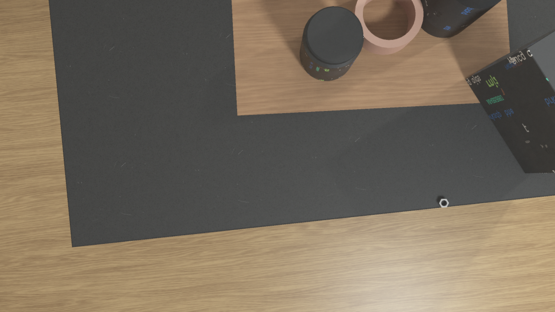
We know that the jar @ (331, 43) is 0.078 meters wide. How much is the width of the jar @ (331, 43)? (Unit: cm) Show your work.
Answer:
Actual size = 7.8 cm (your figure)
There's nothing to calculate: the width is 7.8 cm.
